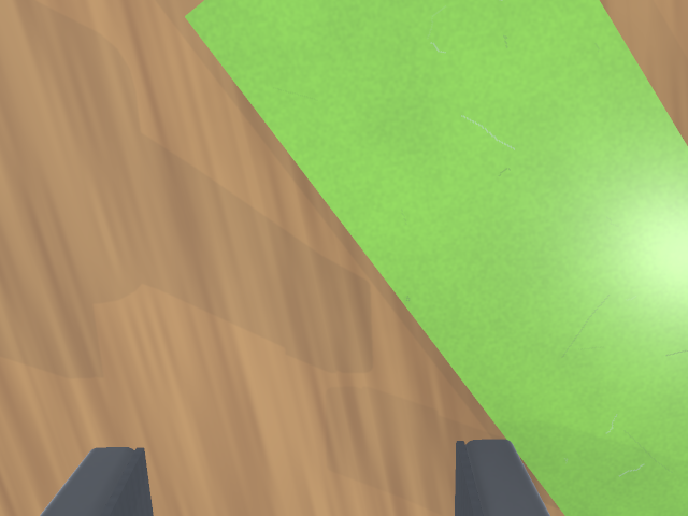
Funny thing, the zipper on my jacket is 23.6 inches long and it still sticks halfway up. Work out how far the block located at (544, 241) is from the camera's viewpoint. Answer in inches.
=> 4.2 inches
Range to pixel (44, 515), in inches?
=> 3.6 inches
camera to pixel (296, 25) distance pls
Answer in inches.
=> 3.9 inches
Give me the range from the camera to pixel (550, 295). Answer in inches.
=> 4.3 inches
